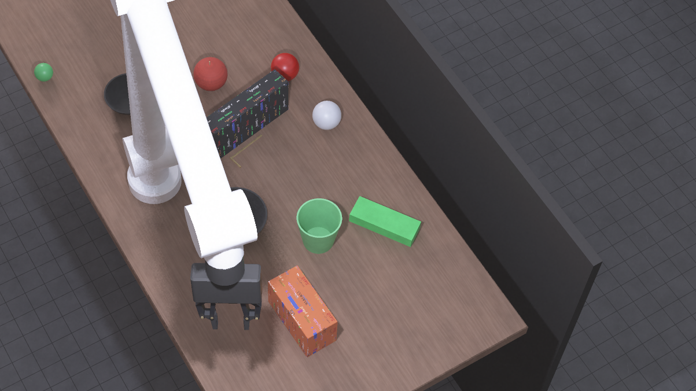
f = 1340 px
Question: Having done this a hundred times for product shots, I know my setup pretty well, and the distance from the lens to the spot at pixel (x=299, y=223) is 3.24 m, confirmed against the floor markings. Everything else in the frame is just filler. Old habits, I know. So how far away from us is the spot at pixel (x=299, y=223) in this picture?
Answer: 3.24 m.

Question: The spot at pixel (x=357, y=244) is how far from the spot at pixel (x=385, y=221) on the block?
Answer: 0.09 m

